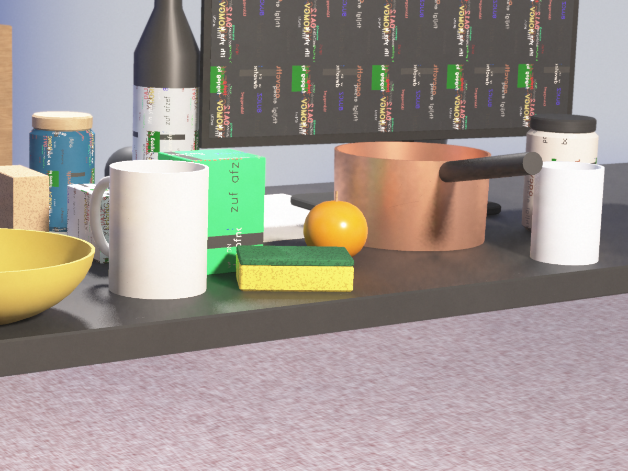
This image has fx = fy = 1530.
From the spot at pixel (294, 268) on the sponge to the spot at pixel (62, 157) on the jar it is 0.36 m.
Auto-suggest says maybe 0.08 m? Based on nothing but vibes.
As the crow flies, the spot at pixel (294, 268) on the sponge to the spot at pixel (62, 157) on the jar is 0.36 m.
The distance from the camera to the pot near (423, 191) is 1.58 m.
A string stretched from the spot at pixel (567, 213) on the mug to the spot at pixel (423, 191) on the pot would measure 0.15 m.
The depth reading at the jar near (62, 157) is 1.62 m.
